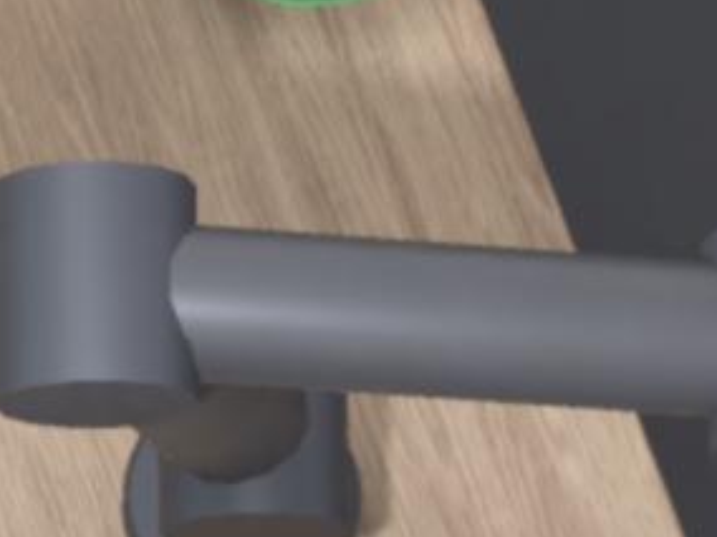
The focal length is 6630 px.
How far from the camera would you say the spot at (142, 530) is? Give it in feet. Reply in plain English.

Maybe 11.5 feet.

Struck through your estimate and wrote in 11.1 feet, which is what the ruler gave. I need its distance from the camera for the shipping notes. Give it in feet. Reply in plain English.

11.1 feet, going by the figure you gave.

